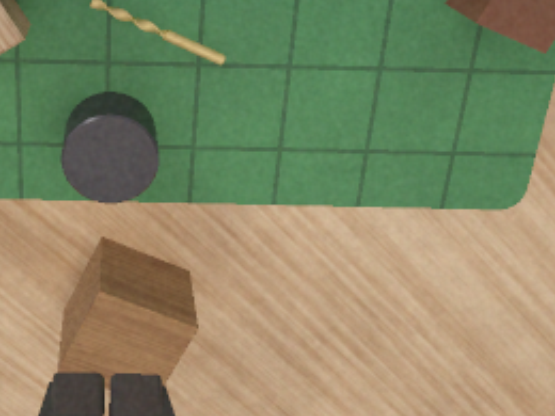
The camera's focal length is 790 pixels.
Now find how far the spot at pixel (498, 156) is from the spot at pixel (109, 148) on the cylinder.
My estimate is 212 millimeters.
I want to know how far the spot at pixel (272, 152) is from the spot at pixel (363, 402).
About 185 millimeters.
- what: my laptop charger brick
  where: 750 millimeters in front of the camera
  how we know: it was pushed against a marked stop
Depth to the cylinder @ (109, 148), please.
It's 377 millimeters away.
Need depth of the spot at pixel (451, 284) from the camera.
Roughly 495 millimeters from the viewpoint.
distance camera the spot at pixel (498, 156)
459 millimeters.
